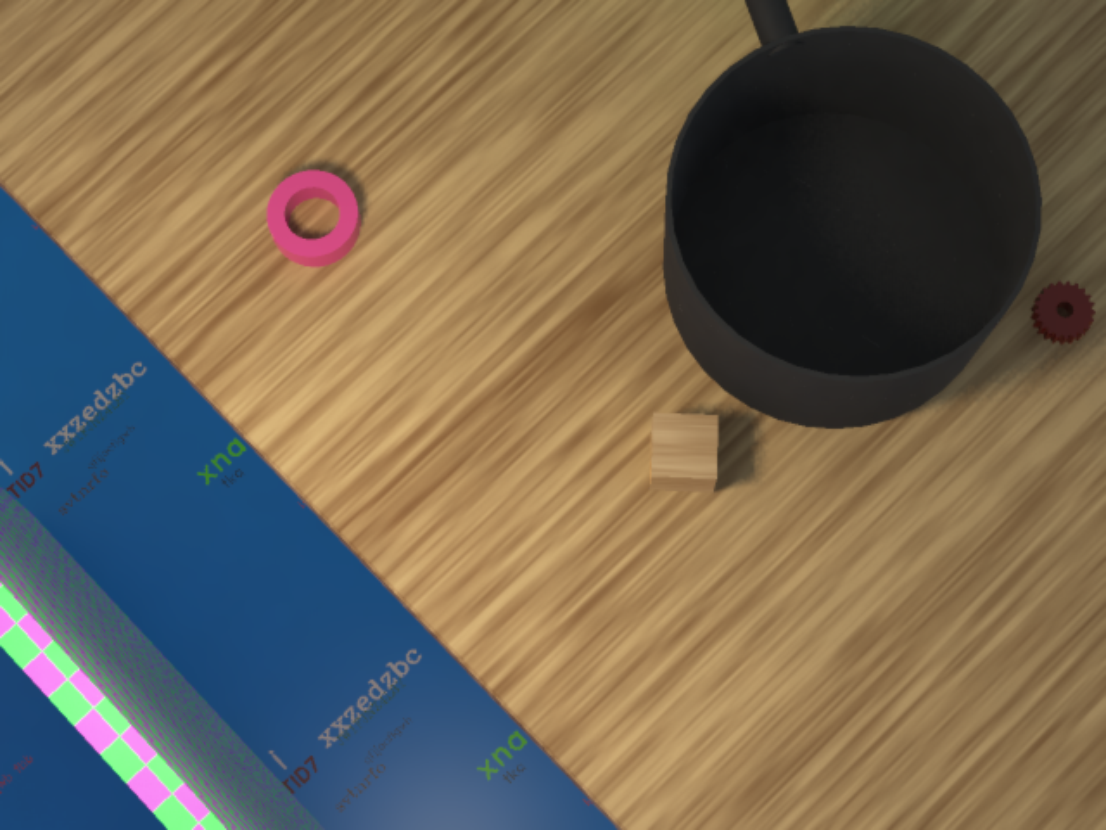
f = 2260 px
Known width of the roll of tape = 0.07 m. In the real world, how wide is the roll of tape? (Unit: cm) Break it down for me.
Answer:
Actual size ≈ 7.0 cm (your figure)
There's nothing to calculate: the width is 7.0 cm.
